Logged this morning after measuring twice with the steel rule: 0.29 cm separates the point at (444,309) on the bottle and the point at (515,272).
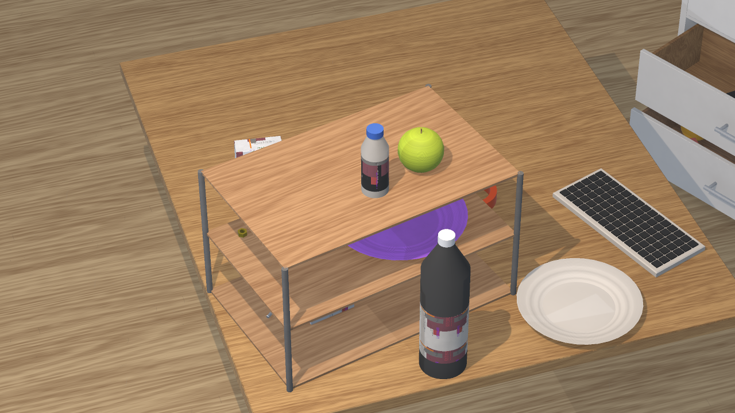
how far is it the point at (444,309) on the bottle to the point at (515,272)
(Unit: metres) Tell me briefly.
I think there's been a mix-up: it looks like 0.29 m, not 0.29 cm.

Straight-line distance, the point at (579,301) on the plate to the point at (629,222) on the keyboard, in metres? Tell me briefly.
approx 0.24 m

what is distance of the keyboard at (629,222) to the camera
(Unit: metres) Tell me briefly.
Maybe 3.89 m.

